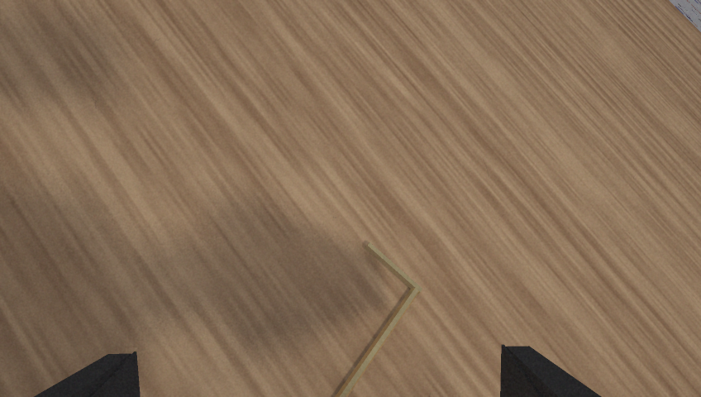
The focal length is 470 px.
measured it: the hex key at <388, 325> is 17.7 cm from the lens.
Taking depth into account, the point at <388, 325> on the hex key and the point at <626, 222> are 15.2 cm apart.
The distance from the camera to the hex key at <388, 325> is 17.7 cm.
